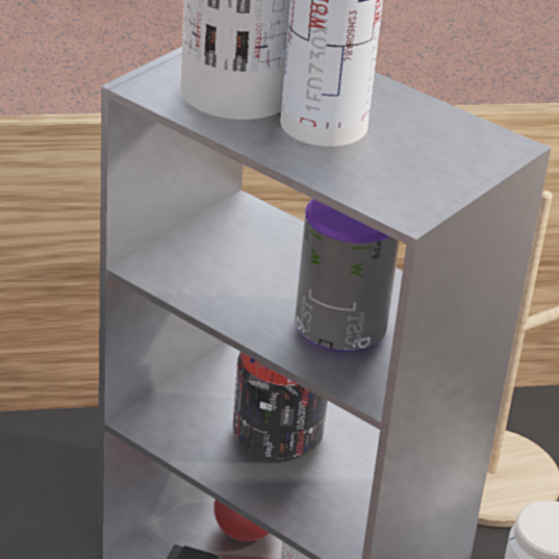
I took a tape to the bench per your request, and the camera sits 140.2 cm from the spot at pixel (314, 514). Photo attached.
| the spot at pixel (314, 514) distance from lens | 140.2 cm. |
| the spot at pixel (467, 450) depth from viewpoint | 138.8 cm. |
